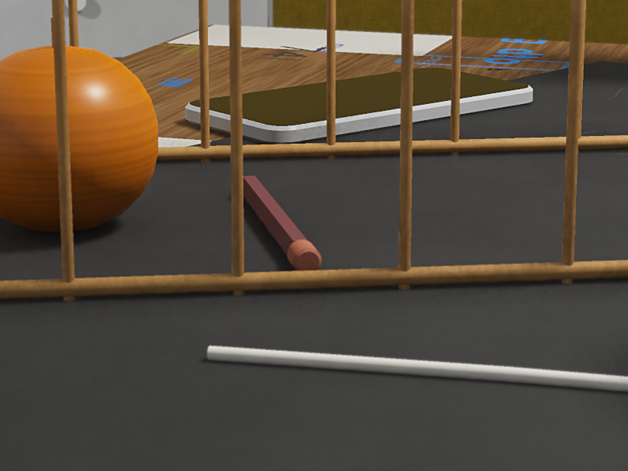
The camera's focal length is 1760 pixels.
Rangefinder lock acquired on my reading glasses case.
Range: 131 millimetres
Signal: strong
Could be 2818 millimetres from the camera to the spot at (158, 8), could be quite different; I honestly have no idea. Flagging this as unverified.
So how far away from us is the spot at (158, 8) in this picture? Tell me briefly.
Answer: The spot at (158, 8) is at a depth of 2332 millimetres.
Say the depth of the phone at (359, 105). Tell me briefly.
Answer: The range from the camera to the phone at (359, 105) is 773 millimetres.
